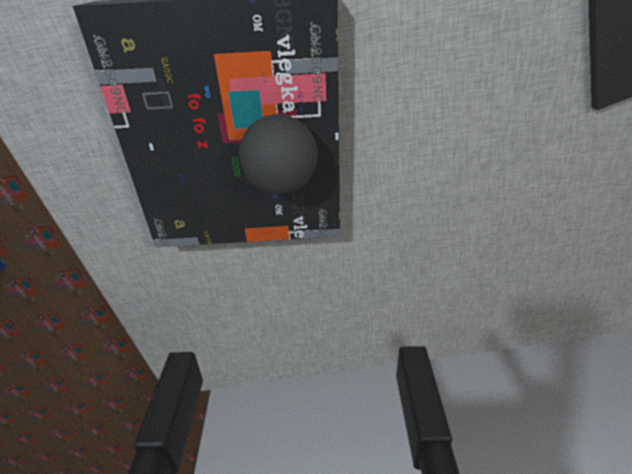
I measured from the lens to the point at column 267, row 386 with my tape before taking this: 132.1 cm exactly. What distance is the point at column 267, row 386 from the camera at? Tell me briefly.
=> The point at column 267, row 386 has a depth from the camera of 132.1 cm.
